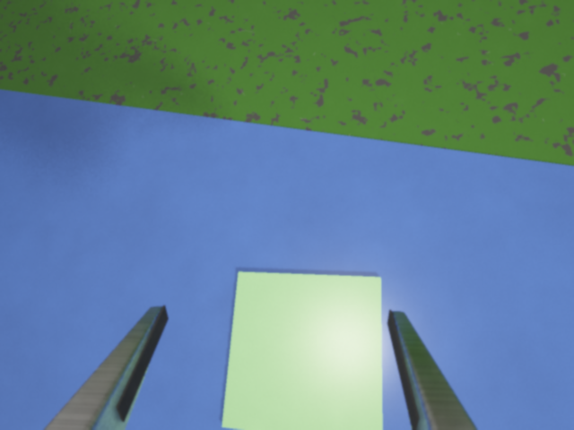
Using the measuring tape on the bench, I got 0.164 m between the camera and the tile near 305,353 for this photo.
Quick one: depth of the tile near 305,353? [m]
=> 0.164 m.
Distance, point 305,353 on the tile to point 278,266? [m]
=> 0.041 m.
